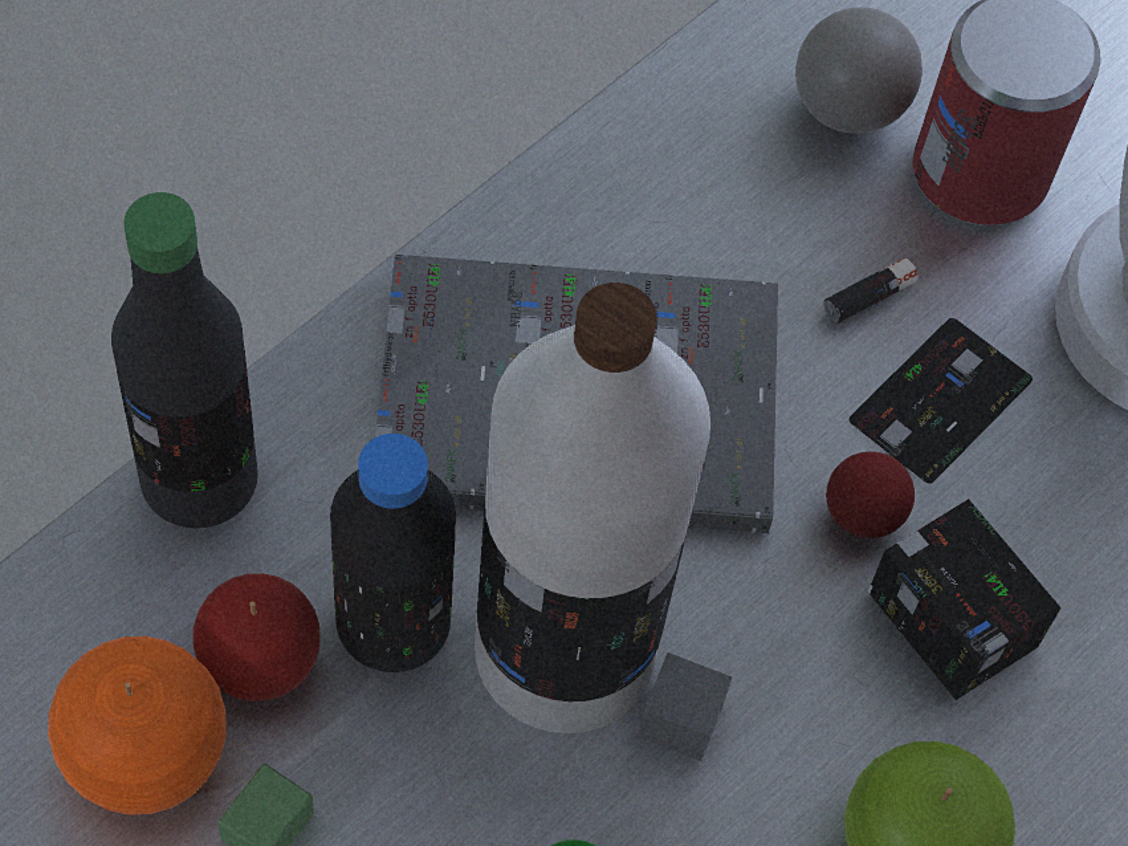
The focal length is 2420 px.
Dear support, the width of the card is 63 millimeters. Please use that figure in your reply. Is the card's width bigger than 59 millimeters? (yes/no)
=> yes
